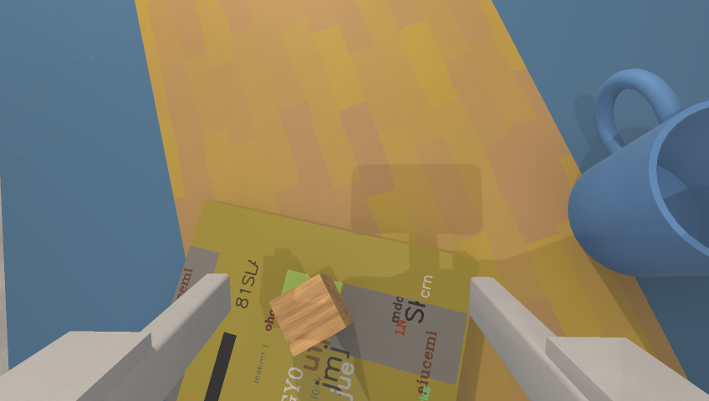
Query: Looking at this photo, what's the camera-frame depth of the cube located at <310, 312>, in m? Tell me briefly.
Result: The cube located at <310, 312> sits about 0.189 metres away.
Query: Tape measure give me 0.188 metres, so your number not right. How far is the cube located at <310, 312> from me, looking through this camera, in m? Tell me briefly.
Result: According to the information above, 0.188 metres.
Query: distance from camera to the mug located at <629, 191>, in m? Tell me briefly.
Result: 0.166 metres from the camera.
